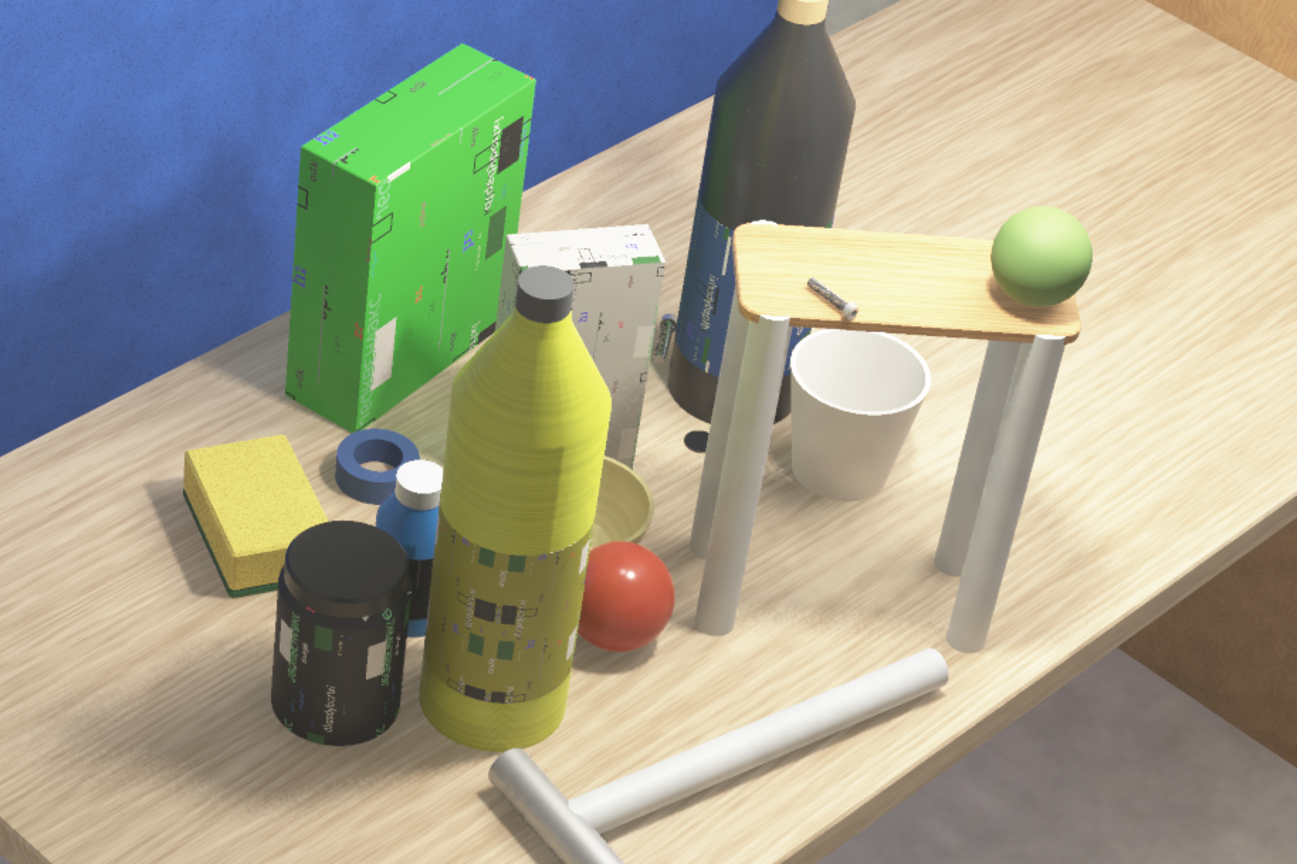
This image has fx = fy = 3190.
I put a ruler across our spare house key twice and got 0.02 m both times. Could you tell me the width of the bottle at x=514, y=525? ~0.09 m
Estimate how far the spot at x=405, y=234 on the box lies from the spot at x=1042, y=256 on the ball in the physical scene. ~0.42 m
